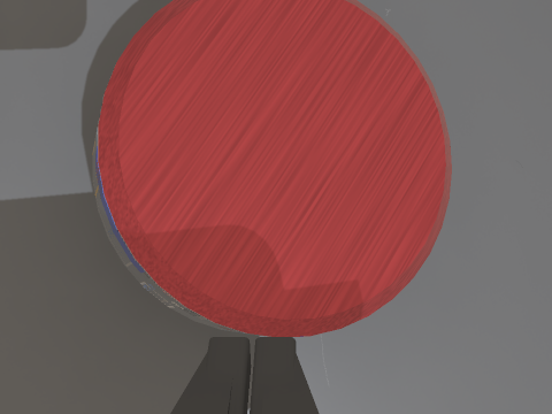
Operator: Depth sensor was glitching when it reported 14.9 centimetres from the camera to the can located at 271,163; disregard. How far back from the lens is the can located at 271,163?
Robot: 15.5 centimetres
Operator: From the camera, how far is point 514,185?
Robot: 21.4 centimetres
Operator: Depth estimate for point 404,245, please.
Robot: 16.2 centimetres
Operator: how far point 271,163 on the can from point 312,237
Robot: 1.9 centimetres
